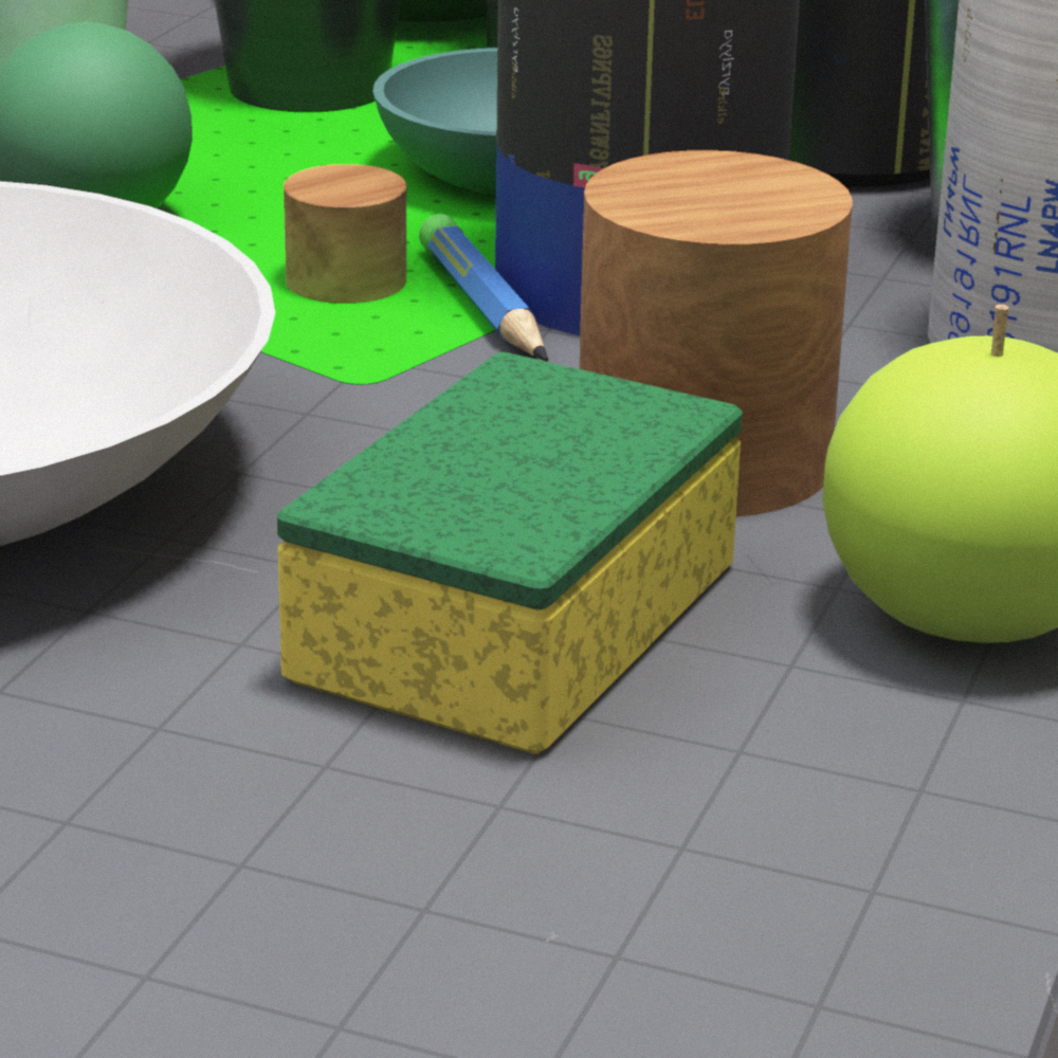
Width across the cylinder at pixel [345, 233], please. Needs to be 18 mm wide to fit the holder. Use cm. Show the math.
Distance from the camera ≈ 70.0 cm
Endpoints: (285, 234), (405, 232)
Size in pixels = sqrt((405 - 285)^2 + (234 - 232)^2) = 120 px
Focal length ≈ 2680 px
Actual size = distance from the camera * size in pixels / focal length = 70.0 * 120 / 2680 = 3.1 cm
